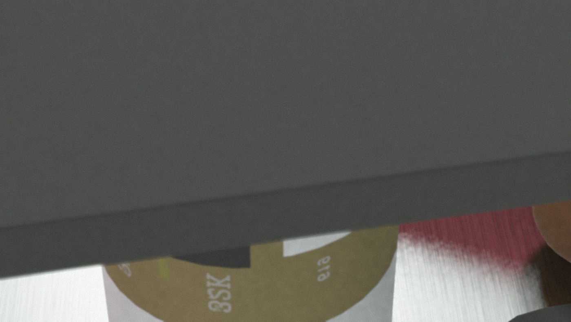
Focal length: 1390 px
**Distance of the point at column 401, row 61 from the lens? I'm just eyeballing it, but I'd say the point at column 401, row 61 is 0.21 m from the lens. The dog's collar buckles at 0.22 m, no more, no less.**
0.19 m

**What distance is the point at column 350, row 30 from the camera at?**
0.184 m

